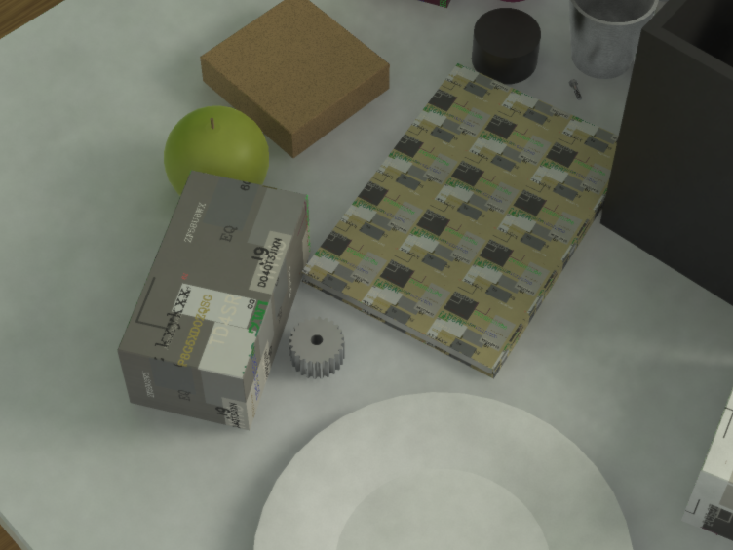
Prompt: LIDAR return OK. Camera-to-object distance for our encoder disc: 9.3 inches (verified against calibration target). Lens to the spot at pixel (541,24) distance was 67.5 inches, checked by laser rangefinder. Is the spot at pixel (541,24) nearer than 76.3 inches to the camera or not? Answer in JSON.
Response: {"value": true}

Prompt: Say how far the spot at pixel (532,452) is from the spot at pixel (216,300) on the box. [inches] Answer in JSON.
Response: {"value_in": 12.3}

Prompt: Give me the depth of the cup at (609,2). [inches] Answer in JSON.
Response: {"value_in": 65.8}

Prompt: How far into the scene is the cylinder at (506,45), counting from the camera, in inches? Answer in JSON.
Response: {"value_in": 64.6}

